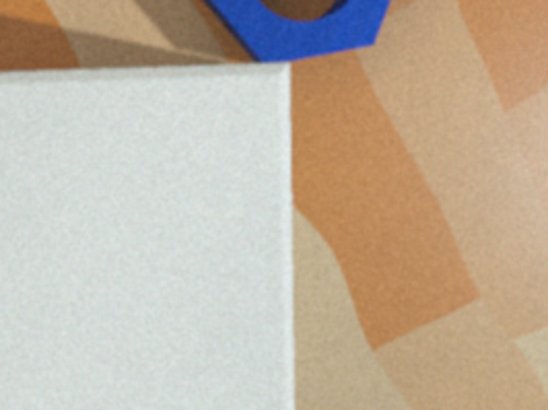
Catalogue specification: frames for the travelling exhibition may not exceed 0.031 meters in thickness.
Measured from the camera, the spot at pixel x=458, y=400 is 0.153 meters away.
